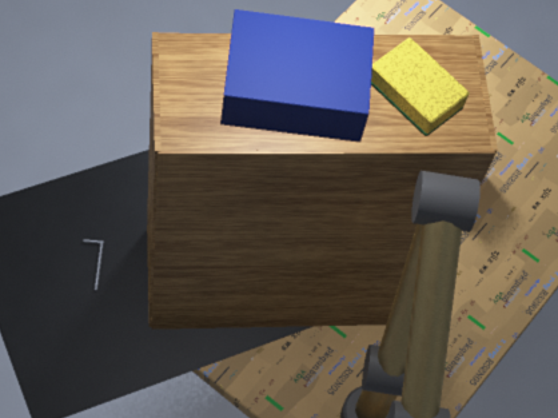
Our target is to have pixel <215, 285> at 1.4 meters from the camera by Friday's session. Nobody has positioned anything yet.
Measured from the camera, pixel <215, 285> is 1.8 meters away.
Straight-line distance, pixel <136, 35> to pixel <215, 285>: 1.4 meters.
